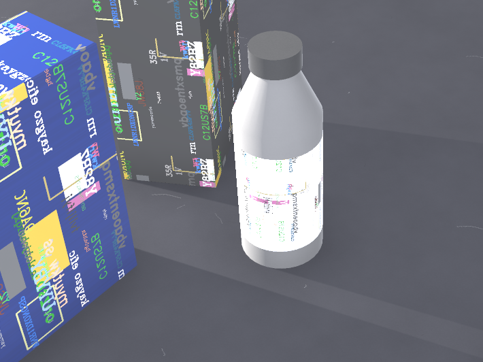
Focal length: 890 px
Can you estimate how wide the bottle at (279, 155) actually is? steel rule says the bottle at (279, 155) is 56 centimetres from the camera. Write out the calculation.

Distance from the camera ~ 56.0 cm (your figure)
Opposite edges: (234, 149), (322, 149)
Size in pixels = 322 - 234 = 88 px
Real size = distance from the camera * size in pixels / focal length = 56.0 * 88 / 890 = 5.5 cm
